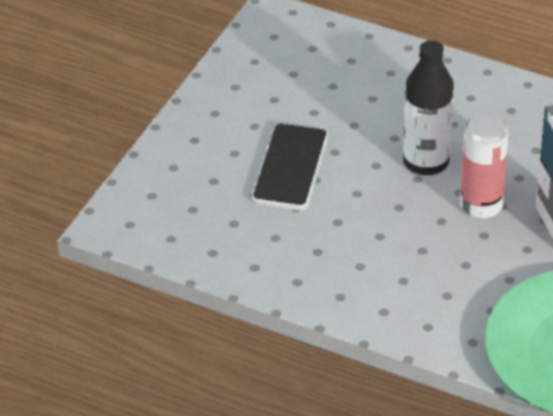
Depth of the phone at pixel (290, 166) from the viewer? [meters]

about 3.03 m

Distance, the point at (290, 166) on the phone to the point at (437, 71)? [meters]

about 0.24 m

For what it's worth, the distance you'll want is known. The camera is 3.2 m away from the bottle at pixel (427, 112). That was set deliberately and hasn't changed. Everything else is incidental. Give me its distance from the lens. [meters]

3.2 m

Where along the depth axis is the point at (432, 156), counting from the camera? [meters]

about 3.26 m

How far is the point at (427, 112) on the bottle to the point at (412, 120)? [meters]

about 0.03 m

